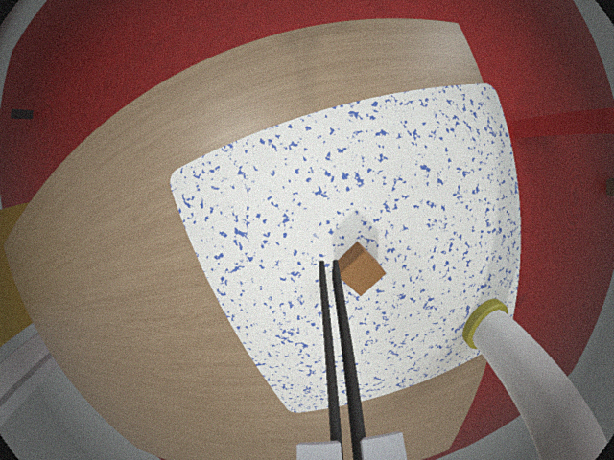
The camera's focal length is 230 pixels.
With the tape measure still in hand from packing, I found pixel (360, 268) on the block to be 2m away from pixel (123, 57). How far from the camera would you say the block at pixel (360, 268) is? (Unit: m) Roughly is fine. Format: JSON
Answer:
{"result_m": 0.24}
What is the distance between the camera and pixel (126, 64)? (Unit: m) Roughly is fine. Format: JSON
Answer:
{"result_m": 0.94}
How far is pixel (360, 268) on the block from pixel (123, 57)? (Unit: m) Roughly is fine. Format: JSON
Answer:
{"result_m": 2}
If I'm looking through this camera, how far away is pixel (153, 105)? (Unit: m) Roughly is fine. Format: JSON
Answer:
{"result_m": 0.24}
